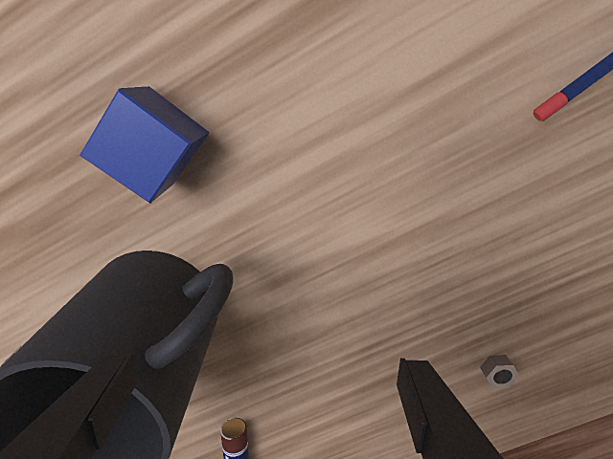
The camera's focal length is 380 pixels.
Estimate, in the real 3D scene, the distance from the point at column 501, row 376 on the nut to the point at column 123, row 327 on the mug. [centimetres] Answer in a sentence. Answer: Measured in 3D, the distance from the point at column 501, row 376 on the nut to the point at column 123, row 327 on the mug is 24.1 cm.
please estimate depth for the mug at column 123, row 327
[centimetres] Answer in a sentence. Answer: The distance between the lens and the mug at column 123, row 327 is 16.4 cm.
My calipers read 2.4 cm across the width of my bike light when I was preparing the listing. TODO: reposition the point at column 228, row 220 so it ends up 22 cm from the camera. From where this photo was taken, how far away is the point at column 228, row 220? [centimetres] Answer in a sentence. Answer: The point at column 228, row 220 is at a depth of 22.2 cm.
